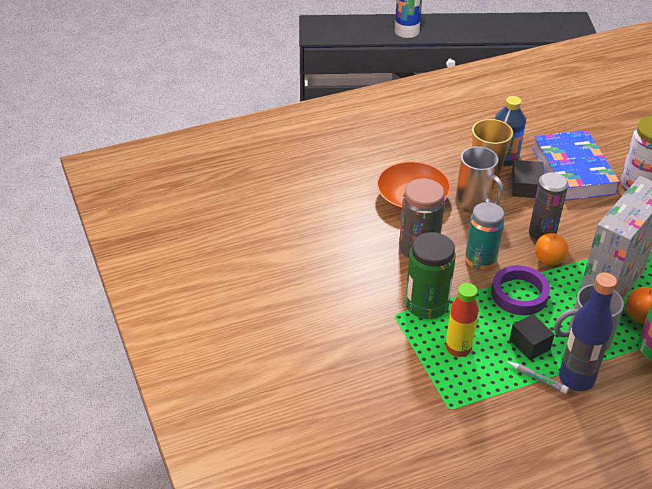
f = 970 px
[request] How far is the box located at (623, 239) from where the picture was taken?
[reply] 5.1 feet
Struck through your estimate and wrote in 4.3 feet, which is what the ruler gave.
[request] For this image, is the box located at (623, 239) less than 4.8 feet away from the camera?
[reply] yes
